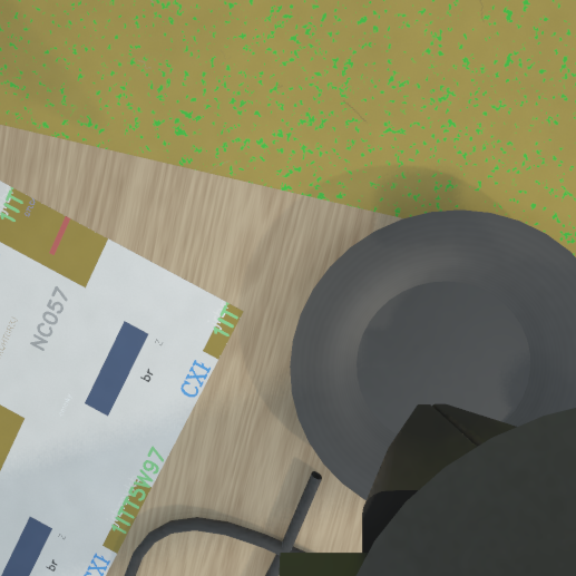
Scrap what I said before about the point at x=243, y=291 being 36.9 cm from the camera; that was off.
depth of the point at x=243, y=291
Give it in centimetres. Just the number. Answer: 17.9
